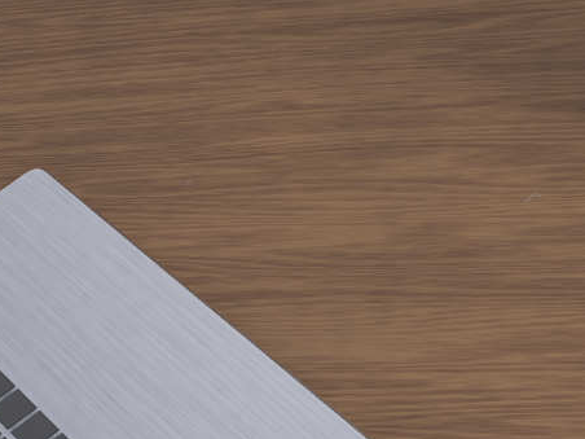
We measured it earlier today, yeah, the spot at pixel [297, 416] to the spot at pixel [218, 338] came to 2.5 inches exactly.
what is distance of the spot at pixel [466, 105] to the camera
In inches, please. 40.7
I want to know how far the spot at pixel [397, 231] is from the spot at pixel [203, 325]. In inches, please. 3.9
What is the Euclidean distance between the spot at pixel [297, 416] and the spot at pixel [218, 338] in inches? 2.5
